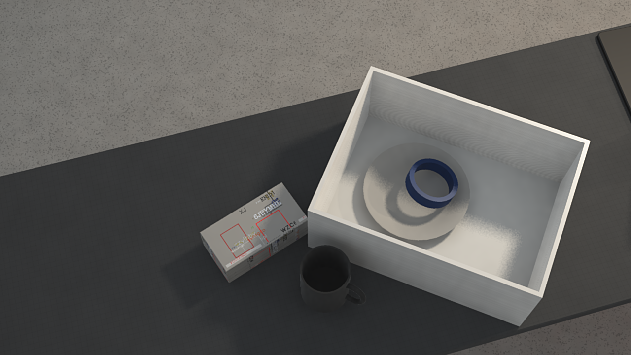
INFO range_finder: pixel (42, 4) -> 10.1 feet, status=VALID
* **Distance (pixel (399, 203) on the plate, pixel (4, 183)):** 2.8 feet.
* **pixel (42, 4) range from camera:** 10.1 feet.
